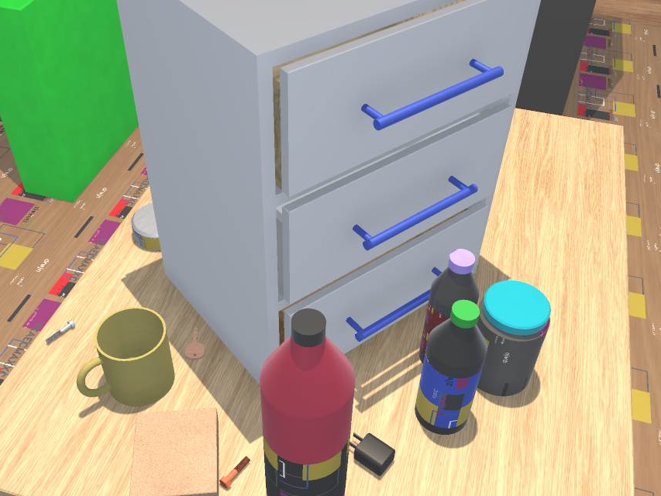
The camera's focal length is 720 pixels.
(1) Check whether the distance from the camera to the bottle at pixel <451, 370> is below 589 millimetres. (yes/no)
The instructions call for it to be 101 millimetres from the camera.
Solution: No
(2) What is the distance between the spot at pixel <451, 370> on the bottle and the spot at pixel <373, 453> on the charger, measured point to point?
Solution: 138 millimetres
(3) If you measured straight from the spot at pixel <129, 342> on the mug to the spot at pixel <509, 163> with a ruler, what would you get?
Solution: 742 millimetres
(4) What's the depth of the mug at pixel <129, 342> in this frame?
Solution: 944 millimetres
